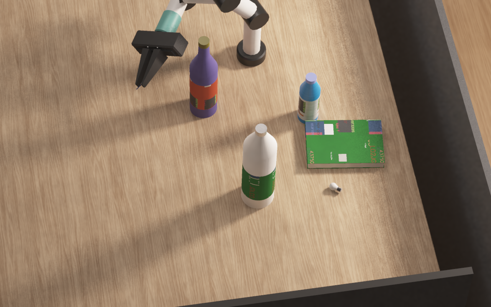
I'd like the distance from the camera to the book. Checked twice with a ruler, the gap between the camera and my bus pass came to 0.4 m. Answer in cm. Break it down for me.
True size ≈ 21.0 cm
Edges: (305, 144), (382, 143)
Size in pixels = √((382 - 305)² + (144 - 143)²) = 77 px
Focal length ≈ 1810 px
Distance from the camera = focal length · true size / size in pixels = 1810 · 21.0 / 77 = 493.6 cm
